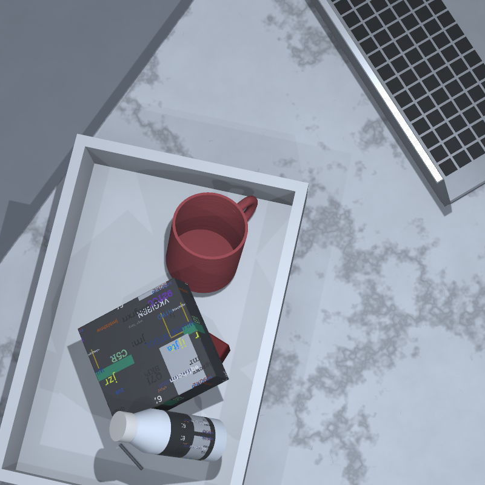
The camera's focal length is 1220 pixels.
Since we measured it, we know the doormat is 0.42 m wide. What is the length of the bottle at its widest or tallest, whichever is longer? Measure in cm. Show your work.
Depth ≈ 123.8 cm
Edge pixels: (109, 425), (226, 441)
Size in the image = sqrt((226 - 109)^2 + (441 - 425)^2) = 118 px
Real size = depth * size in the image / focal length = 123.8 * 118 / 1220 = 12.0 cm
